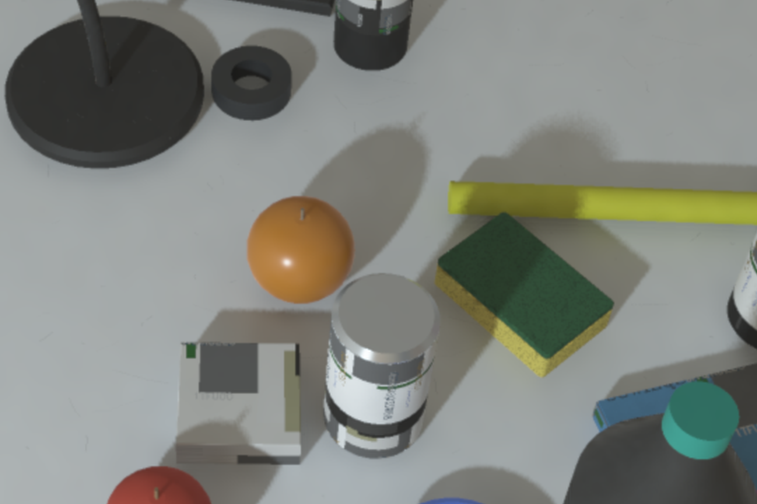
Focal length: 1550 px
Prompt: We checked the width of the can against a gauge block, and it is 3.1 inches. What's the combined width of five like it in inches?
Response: 15.5 inches

